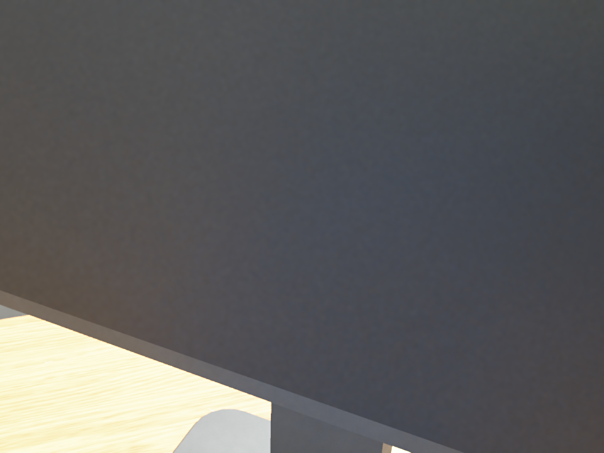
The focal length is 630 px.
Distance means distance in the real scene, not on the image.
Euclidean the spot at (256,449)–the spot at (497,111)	29 centimetres
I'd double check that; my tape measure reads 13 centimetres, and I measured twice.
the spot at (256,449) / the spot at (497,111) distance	13 centimetres
